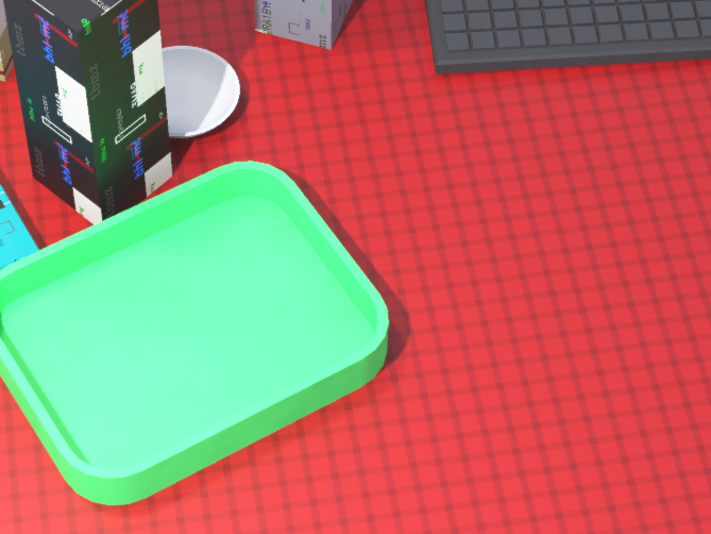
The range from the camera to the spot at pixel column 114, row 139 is 142 centimetres.
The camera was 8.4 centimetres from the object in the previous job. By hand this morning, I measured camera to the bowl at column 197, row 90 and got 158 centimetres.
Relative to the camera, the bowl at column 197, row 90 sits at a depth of 158 centimetres.
